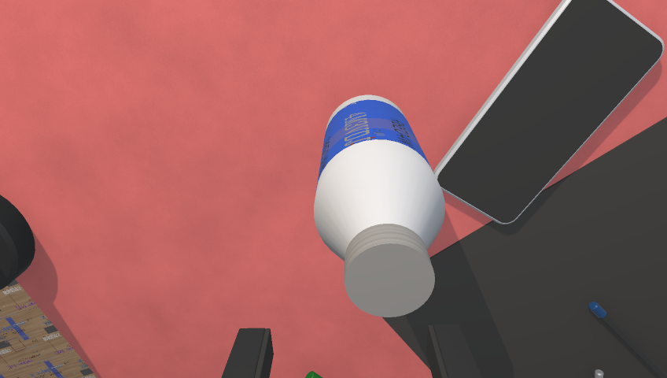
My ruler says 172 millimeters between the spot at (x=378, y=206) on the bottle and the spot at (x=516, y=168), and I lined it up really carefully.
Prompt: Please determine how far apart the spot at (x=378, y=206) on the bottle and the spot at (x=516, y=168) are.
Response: Straight line: 172 millimeters.

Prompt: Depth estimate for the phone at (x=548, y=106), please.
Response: It's 271 millimeters away.

